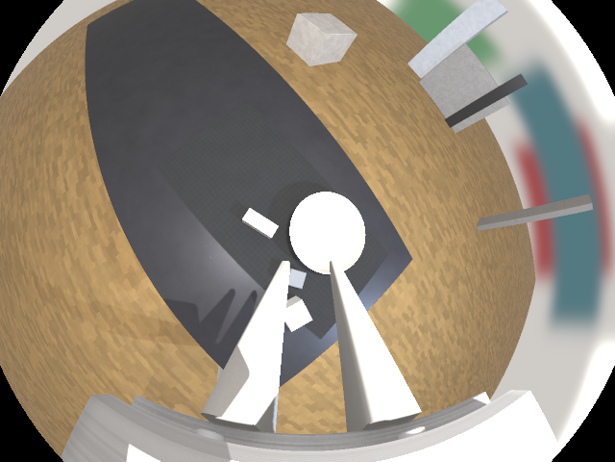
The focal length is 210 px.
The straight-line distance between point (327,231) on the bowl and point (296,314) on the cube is 18.2 cm.
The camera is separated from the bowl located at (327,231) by 44.2 cm.
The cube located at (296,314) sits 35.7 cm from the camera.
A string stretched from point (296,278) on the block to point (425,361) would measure 167.1 cm.
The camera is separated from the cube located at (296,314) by 35.7 cm.
